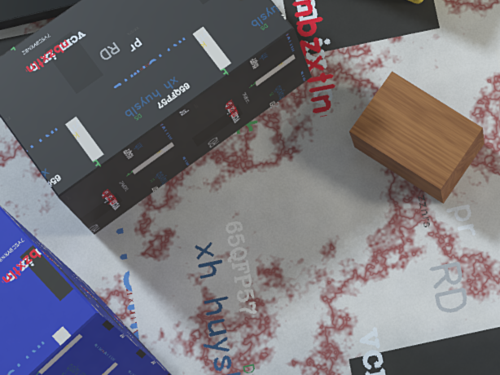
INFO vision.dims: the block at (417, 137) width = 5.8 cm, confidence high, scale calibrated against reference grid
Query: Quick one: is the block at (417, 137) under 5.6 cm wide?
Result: nope
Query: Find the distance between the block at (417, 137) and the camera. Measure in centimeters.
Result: 91 cm
